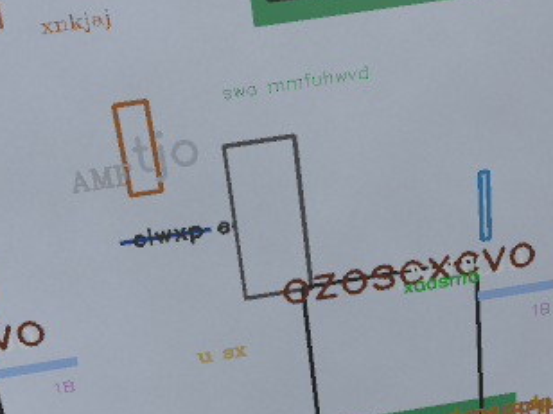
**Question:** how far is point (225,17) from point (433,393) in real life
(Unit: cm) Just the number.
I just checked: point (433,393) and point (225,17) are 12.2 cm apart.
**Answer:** 12.2

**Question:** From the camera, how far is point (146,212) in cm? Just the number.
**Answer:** 26.8

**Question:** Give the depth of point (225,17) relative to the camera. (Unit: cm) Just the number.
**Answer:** 25.2

